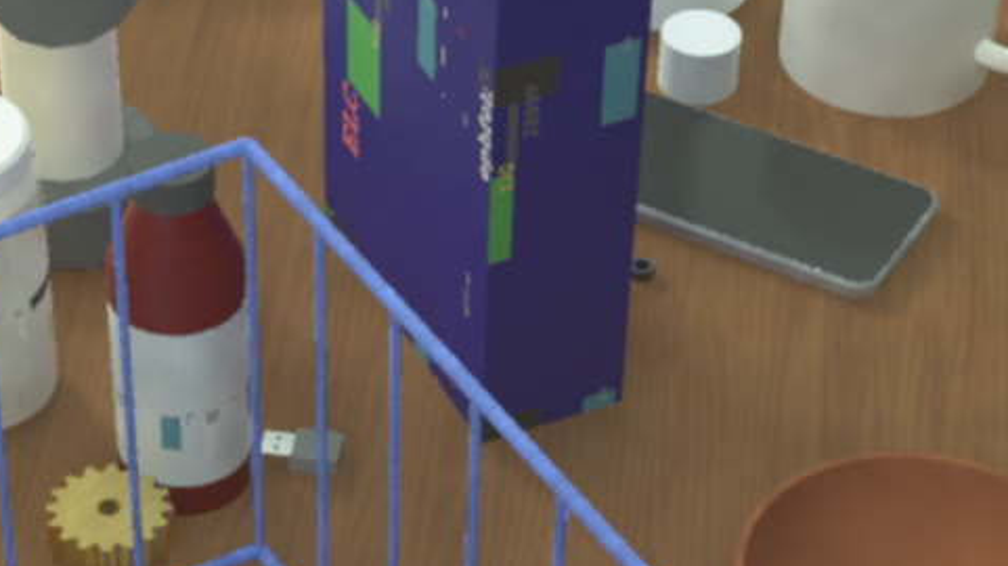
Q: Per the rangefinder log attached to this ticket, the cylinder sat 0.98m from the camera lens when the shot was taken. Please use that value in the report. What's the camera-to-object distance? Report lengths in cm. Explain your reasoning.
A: Depth = 98.0 cm (given)
There's nothing to calculate: the depth is 98.0 cm.
